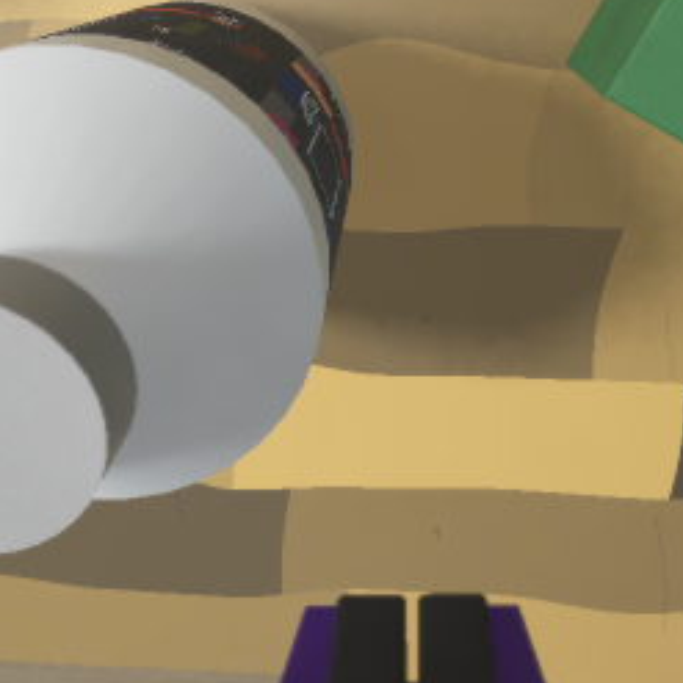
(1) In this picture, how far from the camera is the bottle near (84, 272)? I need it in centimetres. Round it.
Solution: 12 cm
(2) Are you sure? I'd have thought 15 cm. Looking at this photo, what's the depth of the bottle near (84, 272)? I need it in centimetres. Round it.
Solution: 12 cm
